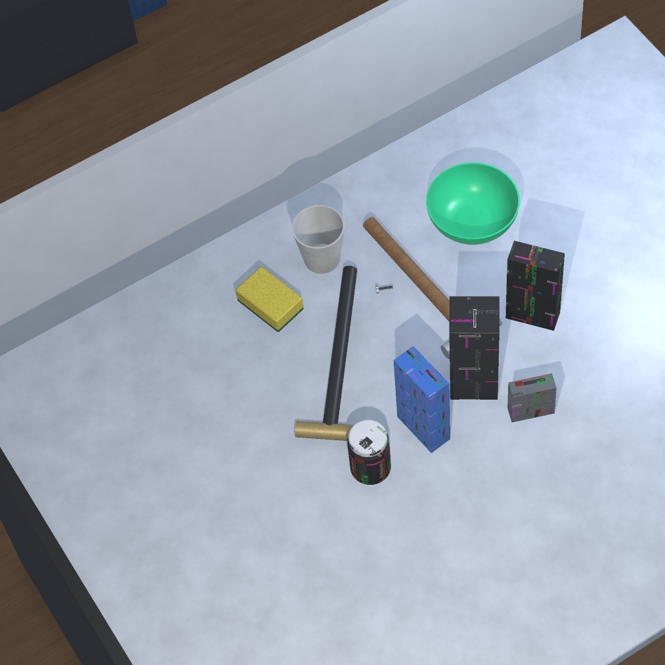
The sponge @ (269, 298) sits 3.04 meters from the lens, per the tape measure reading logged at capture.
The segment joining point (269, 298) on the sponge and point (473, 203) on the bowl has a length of 0.39 meters.
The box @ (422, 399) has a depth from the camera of 2.8 meters.
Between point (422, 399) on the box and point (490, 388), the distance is 0.17 meters.
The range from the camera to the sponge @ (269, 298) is 3.04 meters.
